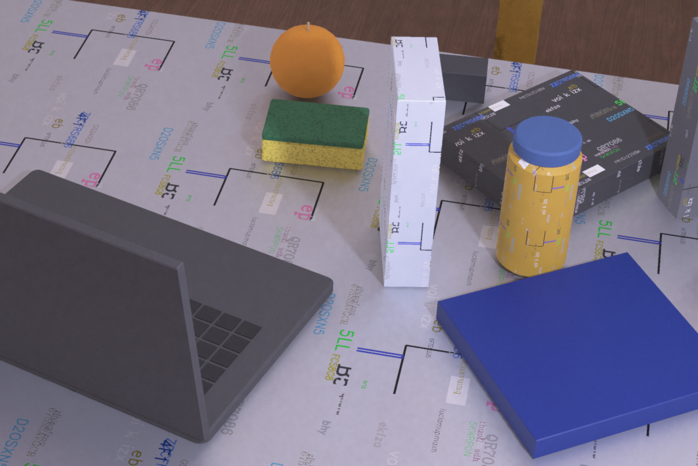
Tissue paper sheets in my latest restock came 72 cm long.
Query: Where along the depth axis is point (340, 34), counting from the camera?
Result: 332.3 cm or so.
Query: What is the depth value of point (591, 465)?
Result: 119.7 cm, roughly.
